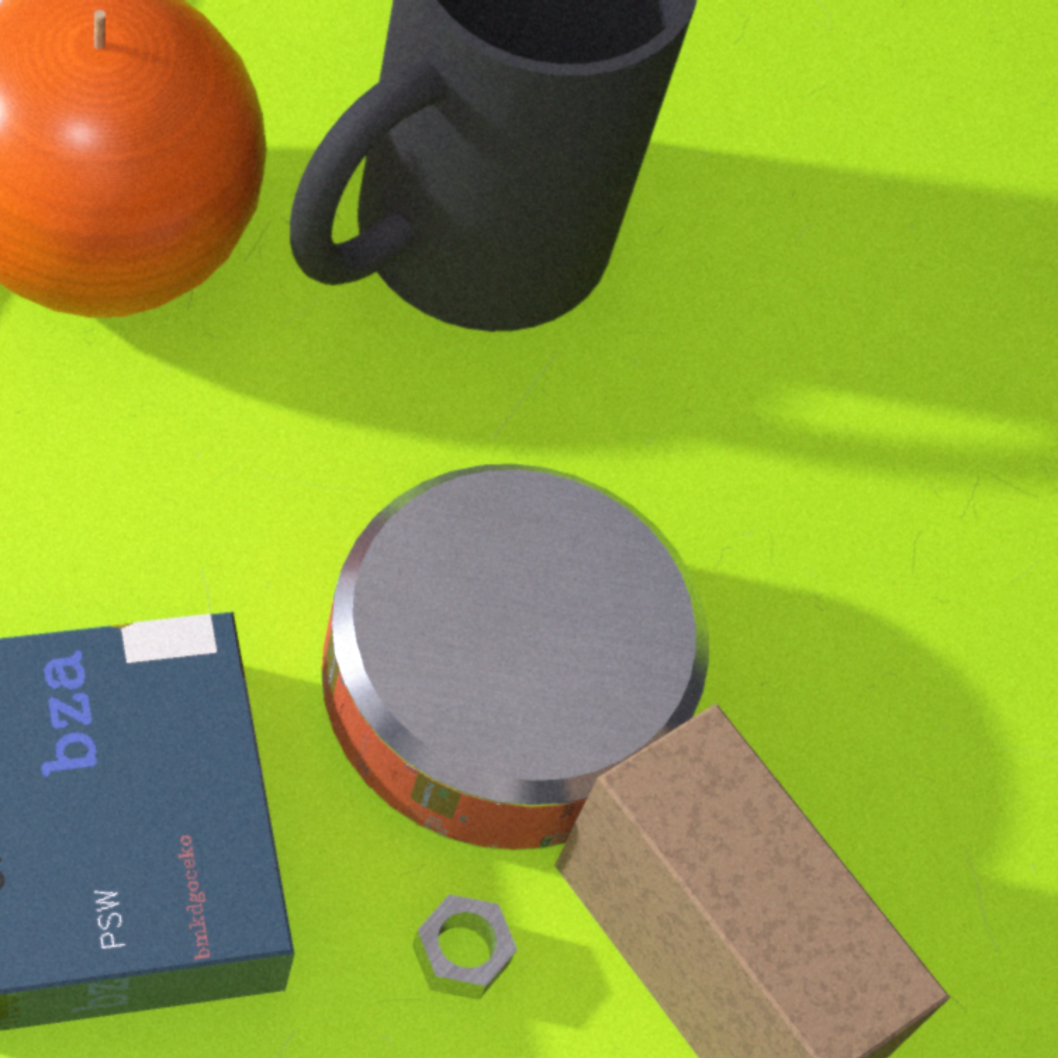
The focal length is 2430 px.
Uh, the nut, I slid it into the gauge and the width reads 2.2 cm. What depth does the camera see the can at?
53.9 cm
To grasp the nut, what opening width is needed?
2.2 cm
